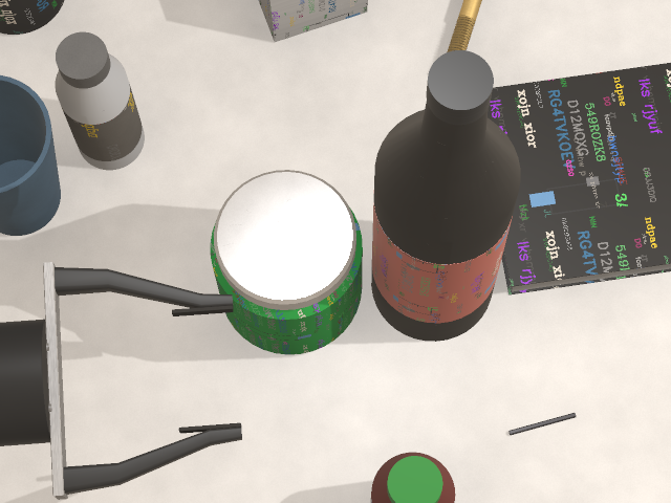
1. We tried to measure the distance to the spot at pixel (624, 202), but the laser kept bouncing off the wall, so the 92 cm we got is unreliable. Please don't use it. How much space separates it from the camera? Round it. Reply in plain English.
The range from the camera to the spot at pixel (624, 202) is 104 cm.
